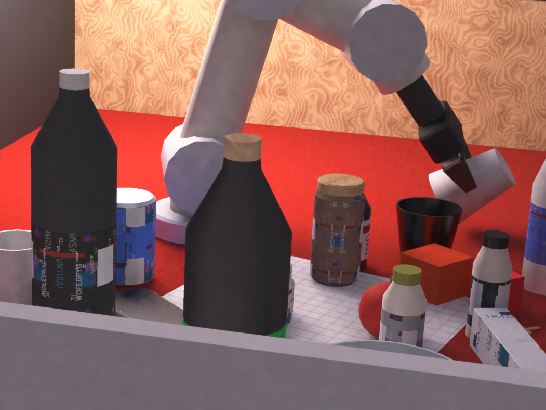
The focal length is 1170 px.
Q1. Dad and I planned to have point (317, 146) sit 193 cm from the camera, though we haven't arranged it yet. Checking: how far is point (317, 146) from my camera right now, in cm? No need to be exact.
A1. about 219 cm

